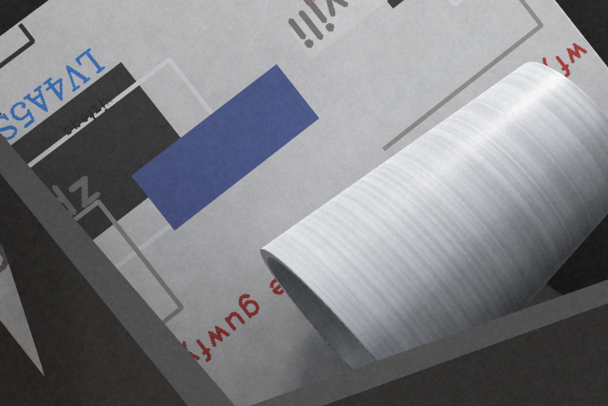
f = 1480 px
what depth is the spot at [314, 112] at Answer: About 459 millimetres.
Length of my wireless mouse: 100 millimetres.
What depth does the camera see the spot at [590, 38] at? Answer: About 582 millimetres.
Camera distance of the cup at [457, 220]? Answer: About 397 millimetres.
